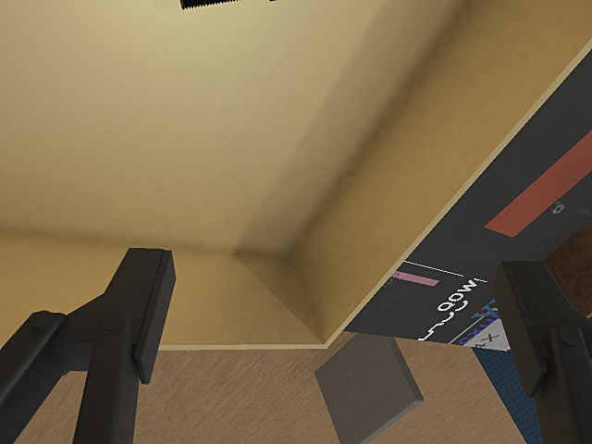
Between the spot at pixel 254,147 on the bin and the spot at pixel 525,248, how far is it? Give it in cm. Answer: 31.2 centimeters.
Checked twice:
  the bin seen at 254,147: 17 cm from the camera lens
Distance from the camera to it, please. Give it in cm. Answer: 17 centimeters.
